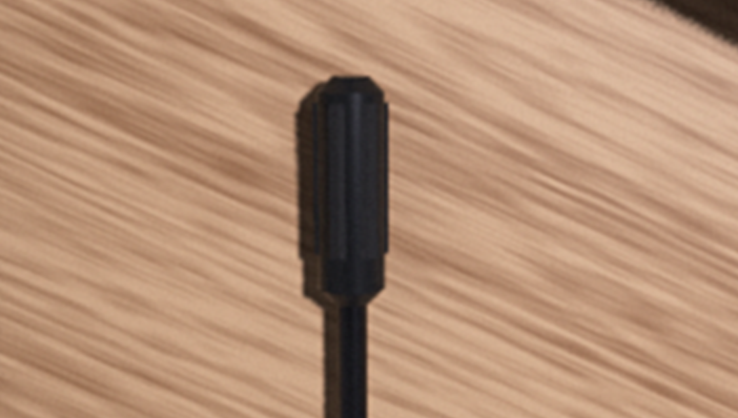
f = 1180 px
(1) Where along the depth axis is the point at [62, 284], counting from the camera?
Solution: 24.2 cm, roughly.
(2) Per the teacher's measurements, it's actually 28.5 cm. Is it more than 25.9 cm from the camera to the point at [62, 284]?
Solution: Yes.
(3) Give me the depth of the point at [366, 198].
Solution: That's 26.2 cm.
